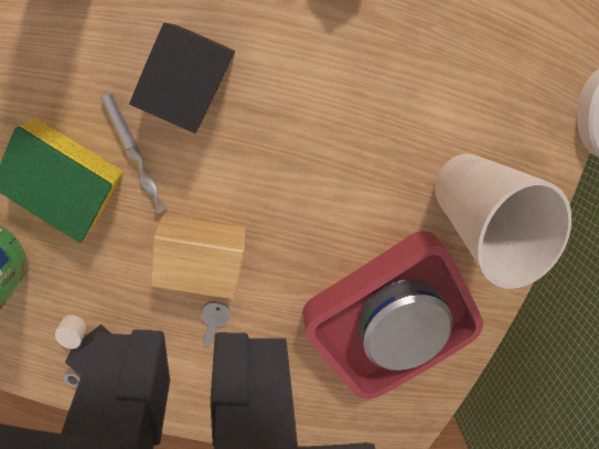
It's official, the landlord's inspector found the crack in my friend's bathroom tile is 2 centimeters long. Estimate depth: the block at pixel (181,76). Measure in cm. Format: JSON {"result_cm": 25.7}
